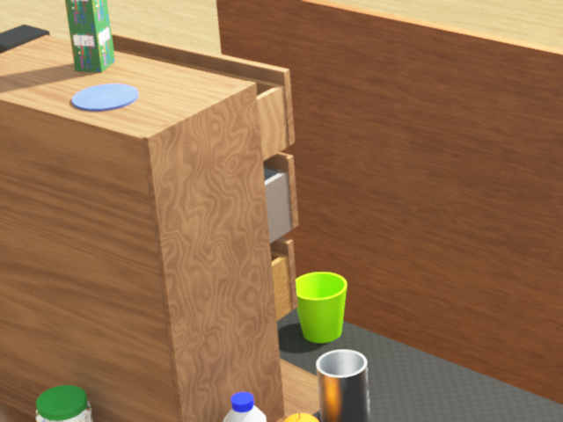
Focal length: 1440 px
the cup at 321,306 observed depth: 2.25 m
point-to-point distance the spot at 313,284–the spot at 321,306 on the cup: 0.08 m
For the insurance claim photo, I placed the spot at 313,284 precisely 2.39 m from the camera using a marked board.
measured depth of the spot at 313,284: 2.39 m
